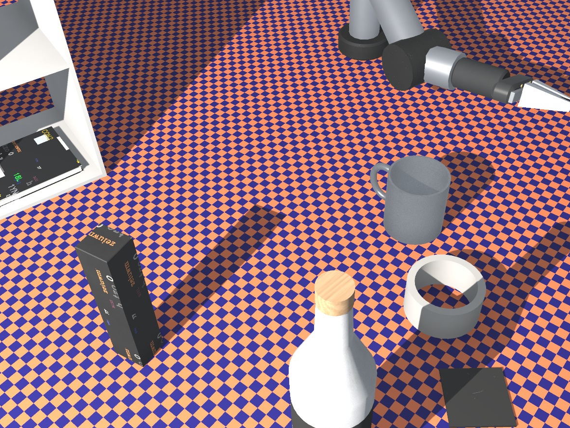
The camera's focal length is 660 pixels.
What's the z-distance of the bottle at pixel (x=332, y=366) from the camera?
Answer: approximately 52.4 centimetres
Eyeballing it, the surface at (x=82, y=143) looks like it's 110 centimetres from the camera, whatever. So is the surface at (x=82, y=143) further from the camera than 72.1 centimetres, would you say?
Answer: yes
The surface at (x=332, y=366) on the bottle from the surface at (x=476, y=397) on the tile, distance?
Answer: approximately 29.5 centimetres
